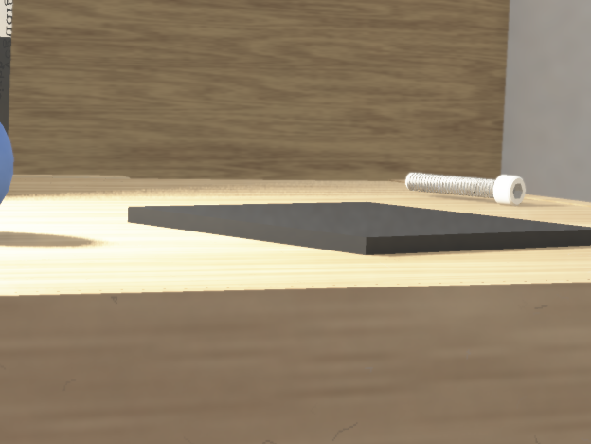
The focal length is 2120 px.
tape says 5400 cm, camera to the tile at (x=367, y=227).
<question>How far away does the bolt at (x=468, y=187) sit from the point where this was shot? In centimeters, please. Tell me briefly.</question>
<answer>Maybe 66.3 cm.</answer>
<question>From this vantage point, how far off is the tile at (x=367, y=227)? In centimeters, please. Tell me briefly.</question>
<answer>About 49.4 cm, going by the photo. Is 5400 cm a typo?</answer>
